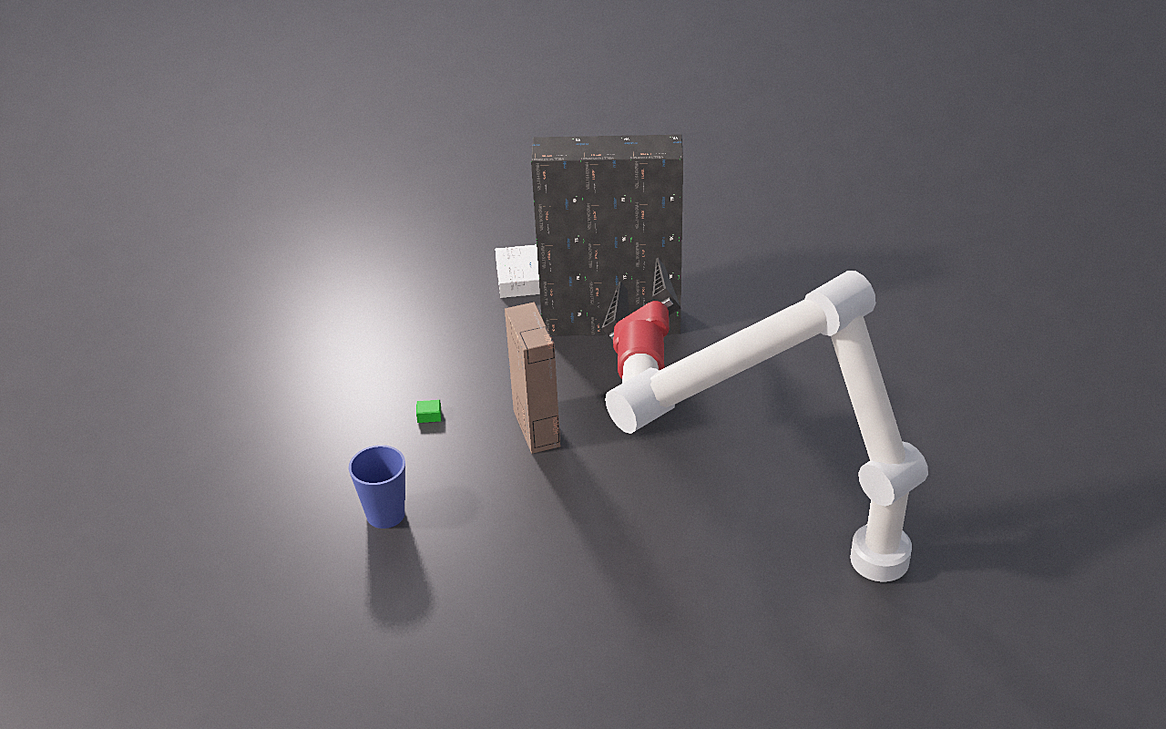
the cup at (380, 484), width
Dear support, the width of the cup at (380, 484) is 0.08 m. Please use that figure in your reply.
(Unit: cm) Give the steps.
Actual size ~ 8.0 cm (from the question)
There's nothing to calculate: the width is 8.0 cm.
